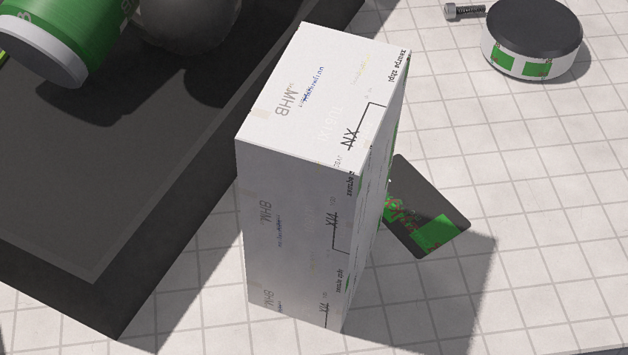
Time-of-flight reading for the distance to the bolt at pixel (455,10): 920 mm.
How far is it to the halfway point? 460 mm
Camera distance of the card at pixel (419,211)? ~747 mm
